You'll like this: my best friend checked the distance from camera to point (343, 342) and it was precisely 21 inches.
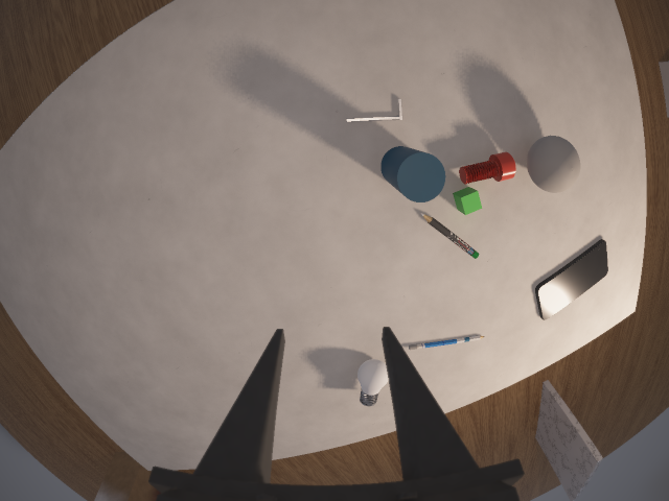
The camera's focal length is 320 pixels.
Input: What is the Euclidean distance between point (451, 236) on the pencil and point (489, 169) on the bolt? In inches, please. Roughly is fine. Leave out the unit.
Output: 5
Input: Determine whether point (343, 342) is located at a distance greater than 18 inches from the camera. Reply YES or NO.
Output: YES.
